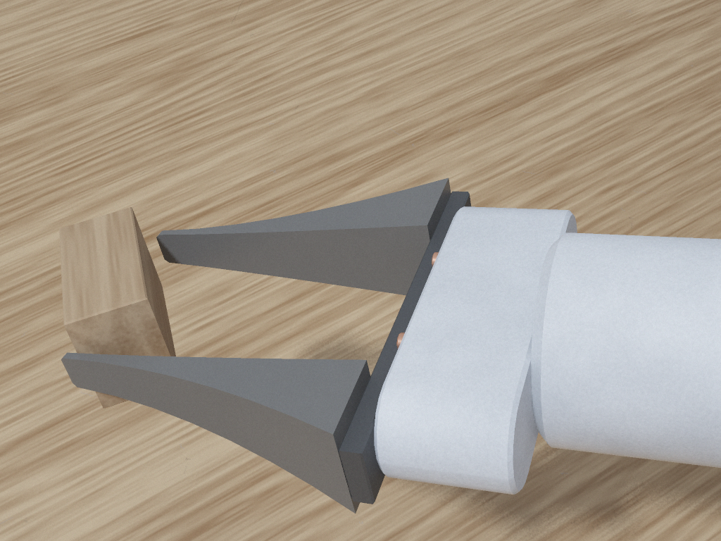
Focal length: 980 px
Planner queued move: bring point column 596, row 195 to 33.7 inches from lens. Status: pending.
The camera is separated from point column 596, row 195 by 24.4 inches.
